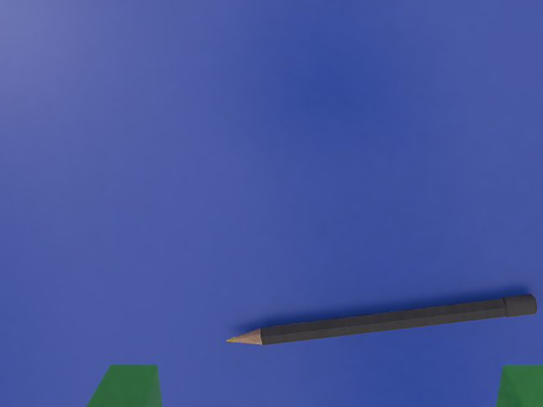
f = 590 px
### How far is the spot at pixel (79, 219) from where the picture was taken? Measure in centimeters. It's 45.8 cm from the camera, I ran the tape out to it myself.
45.8 cm.

